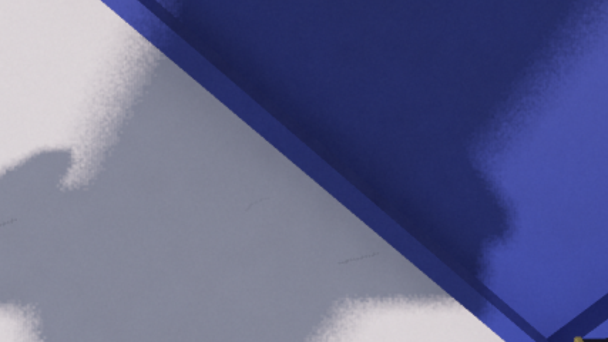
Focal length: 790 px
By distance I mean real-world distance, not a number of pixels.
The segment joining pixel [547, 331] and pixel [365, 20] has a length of 12.3 cm.
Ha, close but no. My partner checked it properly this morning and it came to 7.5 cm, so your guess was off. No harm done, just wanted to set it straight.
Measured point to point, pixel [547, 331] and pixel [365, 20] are 7.5 cm apart.
